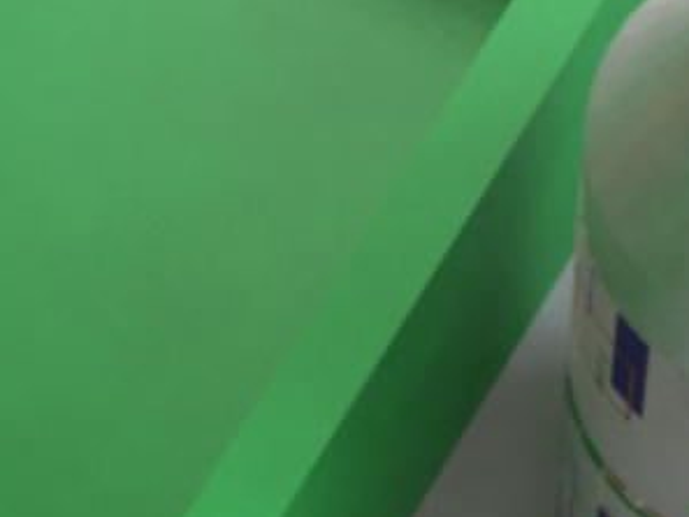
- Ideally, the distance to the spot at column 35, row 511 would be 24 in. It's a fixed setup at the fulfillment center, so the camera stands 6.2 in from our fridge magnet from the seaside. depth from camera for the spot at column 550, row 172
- 32.8 in
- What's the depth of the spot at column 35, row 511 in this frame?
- 33.5 in
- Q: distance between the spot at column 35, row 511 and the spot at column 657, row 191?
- 6.2 in
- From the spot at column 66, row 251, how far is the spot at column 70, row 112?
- 1 in
